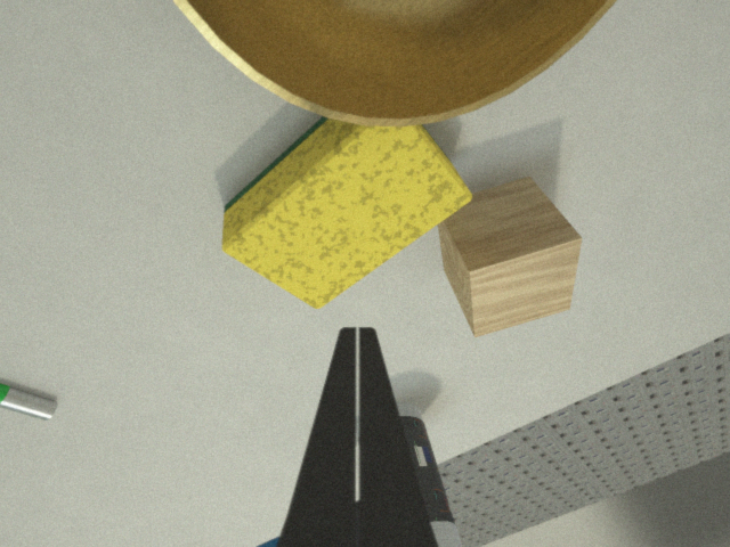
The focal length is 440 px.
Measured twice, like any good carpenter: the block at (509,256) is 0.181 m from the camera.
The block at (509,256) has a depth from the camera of 0.181 m.
